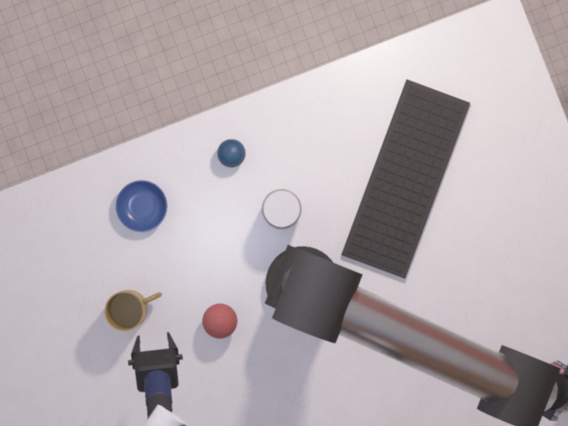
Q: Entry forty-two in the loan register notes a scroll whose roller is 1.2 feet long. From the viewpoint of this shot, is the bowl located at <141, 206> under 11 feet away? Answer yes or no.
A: Yes
